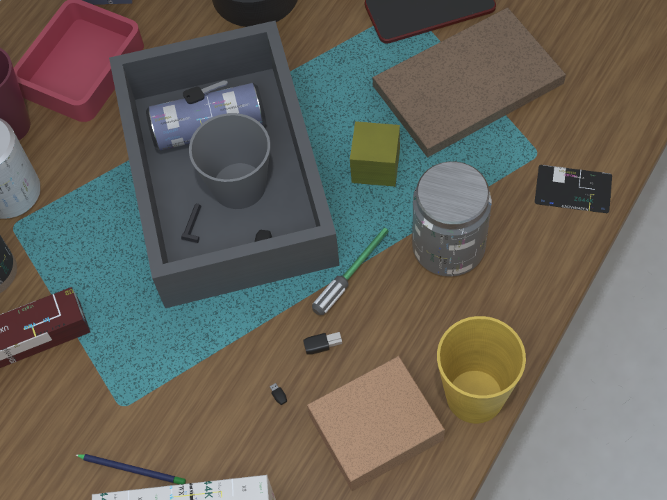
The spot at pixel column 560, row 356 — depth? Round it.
roughly 198 cm
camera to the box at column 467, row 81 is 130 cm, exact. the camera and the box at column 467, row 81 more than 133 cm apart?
no
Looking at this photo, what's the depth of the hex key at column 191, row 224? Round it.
roughly 124 cm
